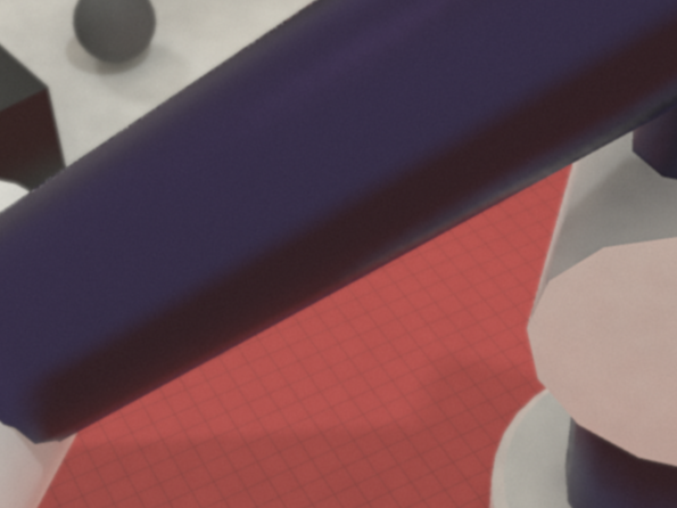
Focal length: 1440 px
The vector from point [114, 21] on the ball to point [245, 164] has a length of 15 inches.
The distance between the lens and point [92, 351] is 16 inches.
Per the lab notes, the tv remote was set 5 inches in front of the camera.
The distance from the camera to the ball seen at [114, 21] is 28 inches.
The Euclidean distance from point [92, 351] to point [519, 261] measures 11 inches.
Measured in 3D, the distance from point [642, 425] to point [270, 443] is 8 inches.
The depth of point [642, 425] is 16 inches.
